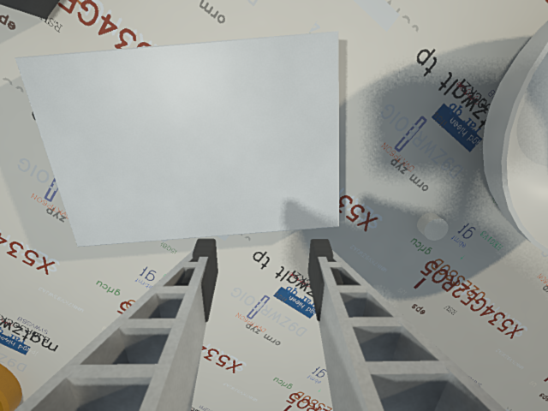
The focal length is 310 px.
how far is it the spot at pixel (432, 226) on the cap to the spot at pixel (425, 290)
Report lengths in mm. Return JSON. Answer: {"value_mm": 73}
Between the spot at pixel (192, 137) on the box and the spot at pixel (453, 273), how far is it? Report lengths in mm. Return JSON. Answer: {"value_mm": 254}
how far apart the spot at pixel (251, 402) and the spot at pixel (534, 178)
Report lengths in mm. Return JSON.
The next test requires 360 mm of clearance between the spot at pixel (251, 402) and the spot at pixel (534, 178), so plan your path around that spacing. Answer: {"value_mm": 339}
